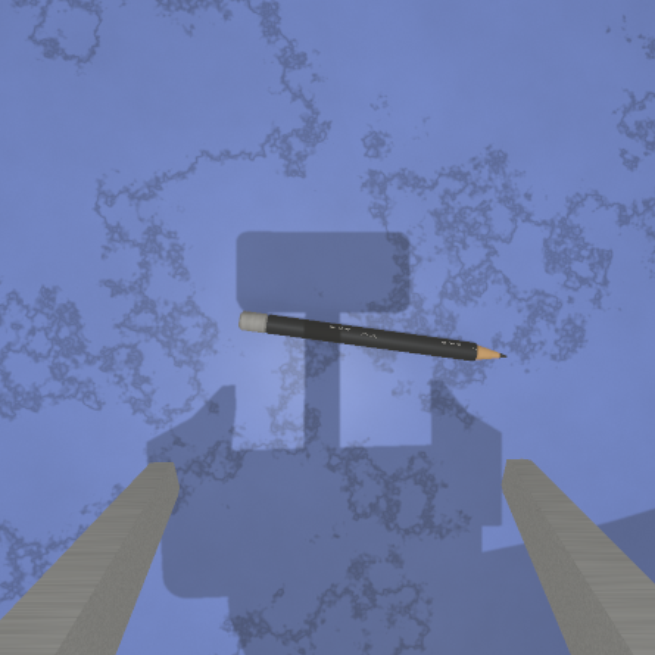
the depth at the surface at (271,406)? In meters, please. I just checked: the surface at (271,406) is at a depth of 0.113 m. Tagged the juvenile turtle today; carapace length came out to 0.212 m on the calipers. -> 0.113 m
